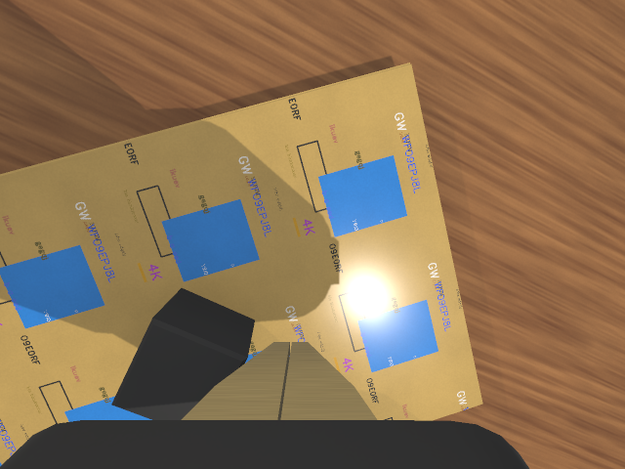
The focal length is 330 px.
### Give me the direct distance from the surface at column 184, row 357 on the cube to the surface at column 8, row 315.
approx. 87 millimeters

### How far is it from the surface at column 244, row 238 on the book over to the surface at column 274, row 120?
approx. 51 millimeters

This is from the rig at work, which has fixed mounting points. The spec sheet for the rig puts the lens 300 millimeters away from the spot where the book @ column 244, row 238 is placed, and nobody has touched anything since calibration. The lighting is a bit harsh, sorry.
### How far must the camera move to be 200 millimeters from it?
100 millimeters

